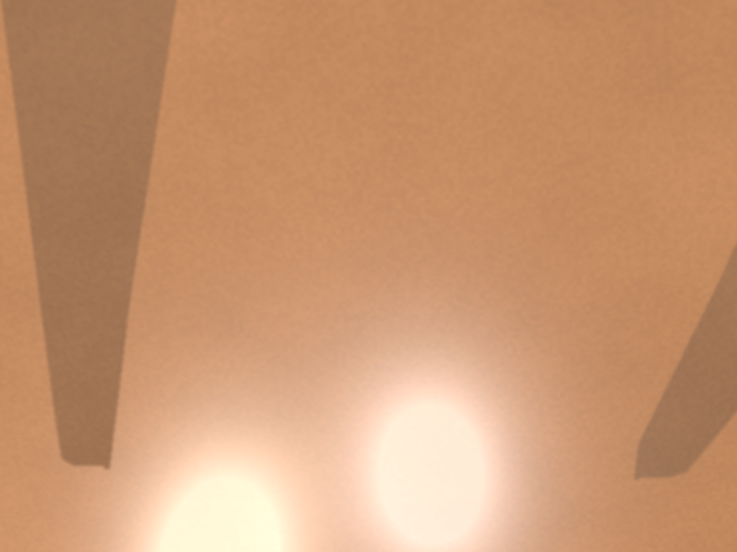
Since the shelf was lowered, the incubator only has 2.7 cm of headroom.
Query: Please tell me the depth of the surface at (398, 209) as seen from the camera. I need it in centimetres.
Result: The range from the camera to the surface at (398, 209) is 12.2 cm.
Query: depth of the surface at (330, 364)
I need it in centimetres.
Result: The surface at (330, 364) sits 13.3 cm from the camera.
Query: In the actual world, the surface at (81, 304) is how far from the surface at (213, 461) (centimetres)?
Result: From the surface at (81, 304) to the surface at (213, 461) it is 2.8 cm.
